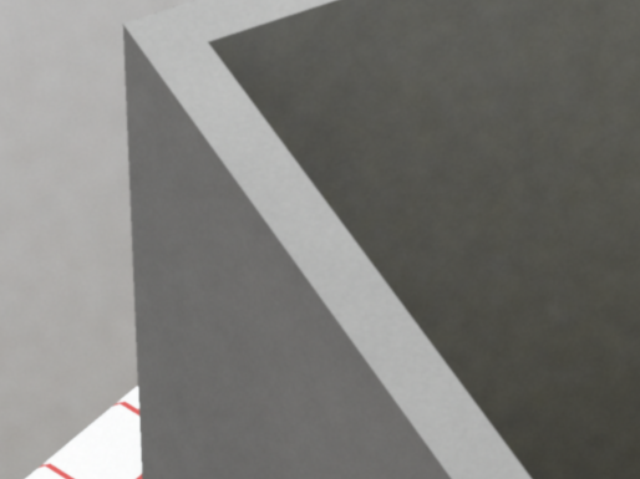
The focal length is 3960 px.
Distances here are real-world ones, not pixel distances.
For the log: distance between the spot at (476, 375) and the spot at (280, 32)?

about 8.2 centimeters

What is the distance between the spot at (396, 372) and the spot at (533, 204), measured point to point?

about 9.6 centimeters

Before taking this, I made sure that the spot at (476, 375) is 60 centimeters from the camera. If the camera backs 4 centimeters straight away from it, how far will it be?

64 centimeters

